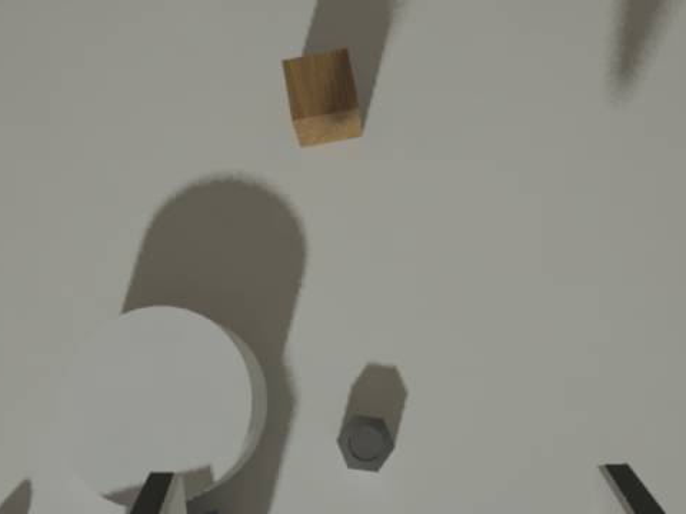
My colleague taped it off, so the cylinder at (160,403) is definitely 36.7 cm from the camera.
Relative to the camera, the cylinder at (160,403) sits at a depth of 36.7 cm.
